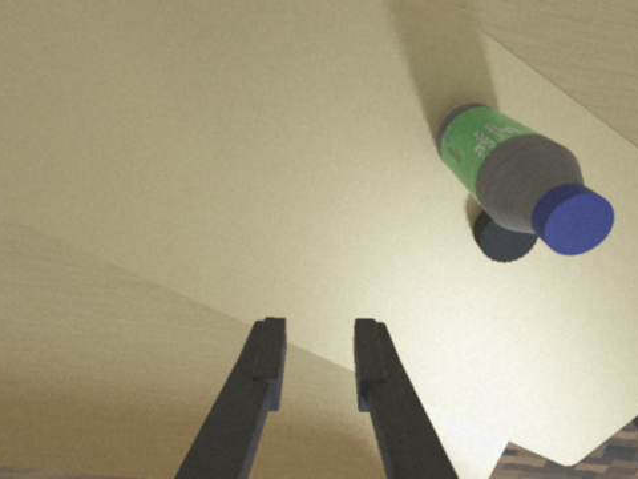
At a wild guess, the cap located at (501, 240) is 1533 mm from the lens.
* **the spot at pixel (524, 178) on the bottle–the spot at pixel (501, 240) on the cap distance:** 141 mm
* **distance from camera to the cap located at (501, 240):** 338 mm
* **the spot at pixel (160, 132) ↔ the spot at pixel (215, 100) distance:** 48 mm
